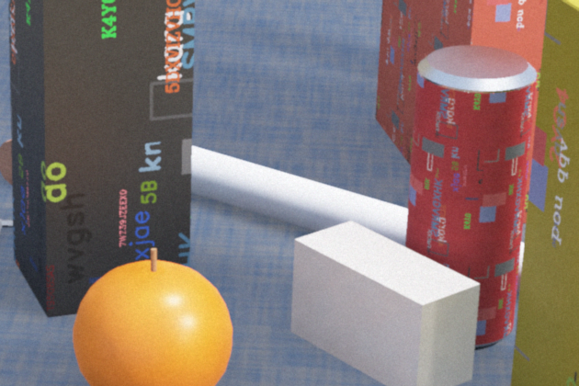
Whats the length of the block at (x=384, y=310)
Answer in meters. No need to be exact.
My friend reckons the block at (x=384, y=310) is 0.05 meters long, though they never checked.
Along its longest axis, the block at (x=384, y=310) measures 0.09 meters.
